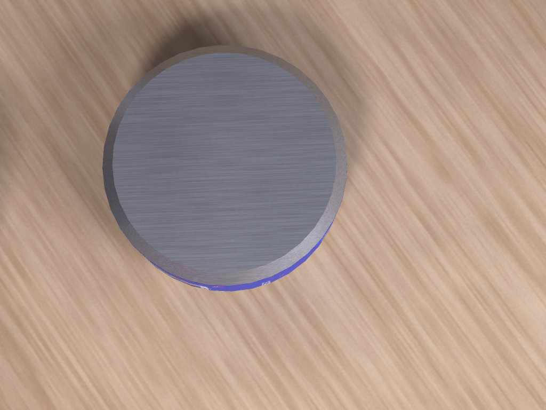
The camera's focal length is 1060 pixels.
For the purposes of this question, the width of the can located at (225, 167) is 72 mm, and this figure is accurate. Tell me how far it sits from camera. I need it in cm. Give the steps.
Real span = 7.2 cm, as given
Edge pixels: (136, 83), (315, 250)
Span in the image = sqrt((315 - 136)**2 + (250 - 83)**2) = 245 px
Distance = focal length * real span / span in the image = 1060 * 7.2 / 245 = 31.2 cm
